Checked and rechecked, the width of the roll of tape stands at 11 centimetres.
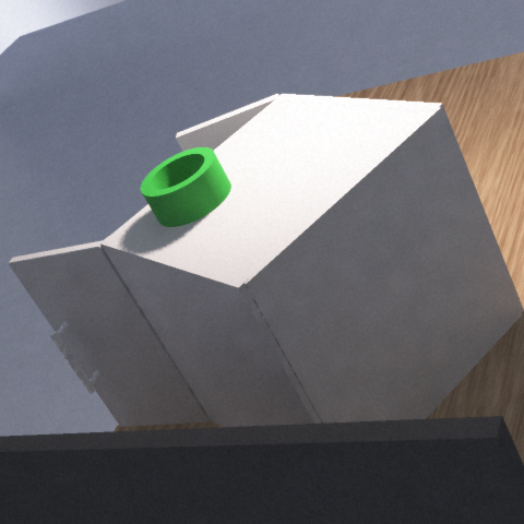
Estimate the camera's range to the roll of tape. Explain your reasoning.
Actual size: about 11.0 cm, as given
Edges: (149, 207), (222, 168)
Size in pixels = sqrt((222 - 149)^2 + (207 - 168)^2) = 83 px
Focal length: about 1040 px
Distance = focal length * actual size / size in pixels = 1040 * 11.0 / 83 = 137.8 cm
